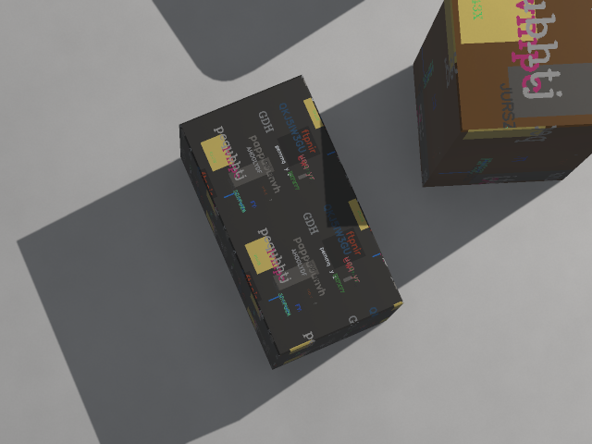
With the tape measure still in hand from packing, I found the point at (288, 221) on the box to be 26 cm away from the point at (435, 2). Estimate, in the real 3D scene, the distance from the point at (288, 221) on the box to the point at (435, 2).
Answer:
26 cm
